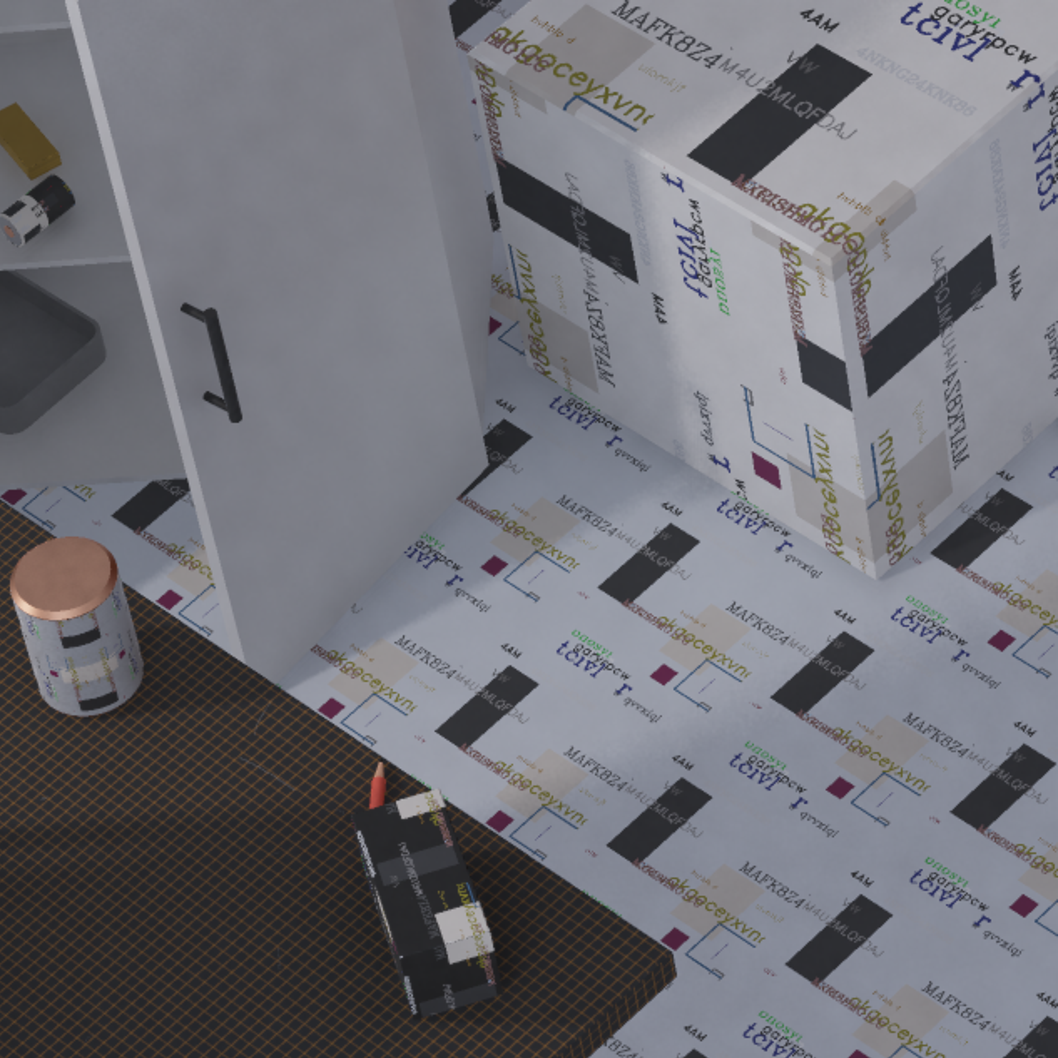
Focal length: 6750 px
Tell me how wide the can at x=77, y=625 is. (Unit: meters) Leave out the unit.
0.07
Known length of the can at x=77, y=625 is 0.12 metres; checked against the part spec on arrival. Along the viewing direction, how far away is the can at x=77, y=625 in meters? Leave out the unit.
4.36
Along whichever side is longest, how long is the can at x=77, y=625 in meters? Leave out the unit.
0.12
